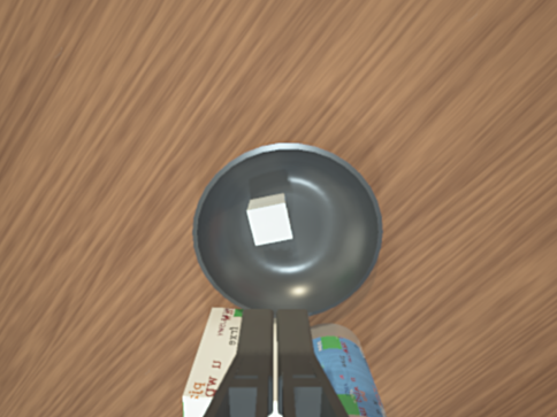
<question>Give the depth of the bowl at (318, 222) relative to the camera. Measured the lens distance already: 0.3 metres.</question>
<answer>It's 0.3 metres, as stated.</answer>
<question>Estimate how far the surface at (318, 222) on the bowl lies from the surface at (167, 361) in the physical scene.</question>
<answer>I get 0.256 metres.</answer>
